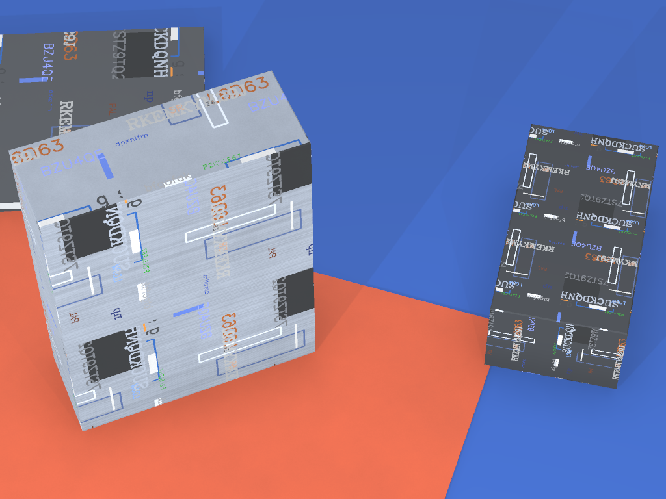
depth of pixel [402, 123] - 1.41 m
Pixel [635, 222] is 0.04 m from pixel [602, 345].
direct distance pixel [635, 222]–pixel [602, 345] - 0.04 m
